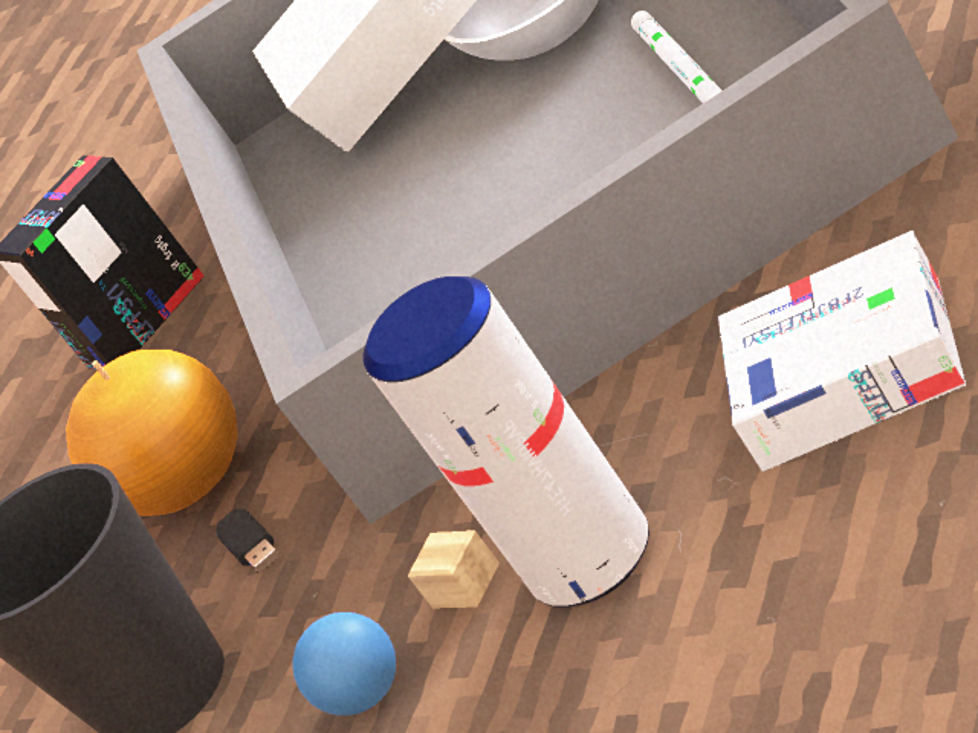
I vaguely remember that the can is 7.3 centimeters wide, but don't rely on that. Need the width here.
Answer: 5.2 centimeters.
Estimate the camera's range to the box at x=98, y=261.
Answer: 125.7 centimeters.
